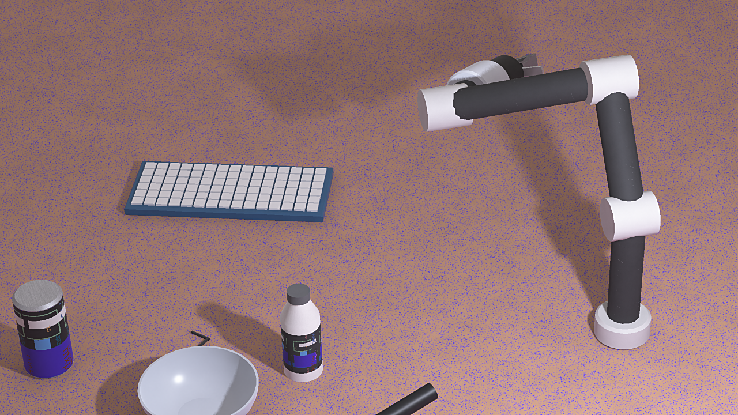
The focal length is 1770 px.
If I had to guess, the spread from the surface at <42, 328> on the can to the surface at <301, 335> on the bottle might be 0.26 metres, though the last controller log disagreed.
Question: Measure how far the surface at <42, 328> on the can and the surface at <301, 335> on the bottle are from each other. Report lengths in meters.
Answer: 0.34

